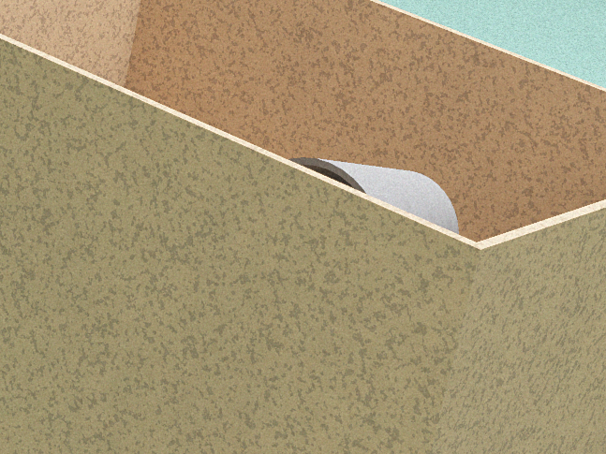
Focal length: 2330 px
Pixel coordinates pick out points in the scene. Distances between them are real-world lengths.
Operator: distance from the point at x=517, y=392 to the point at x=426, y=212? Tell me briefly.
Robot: roughly 8.9 cm
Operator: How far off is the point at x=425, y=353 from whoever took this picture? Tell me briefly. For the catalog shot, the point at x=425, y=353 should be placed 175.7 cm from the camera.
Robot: Close to 90.1 cm.
